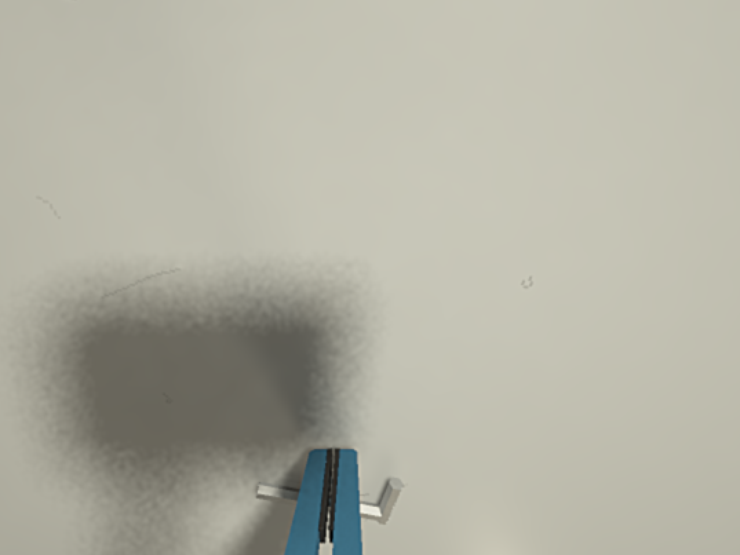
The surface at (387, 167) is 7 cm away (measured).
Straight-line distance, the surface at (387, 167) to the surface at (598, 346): 6 cm.
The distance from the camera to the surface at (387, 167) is 7 cm.
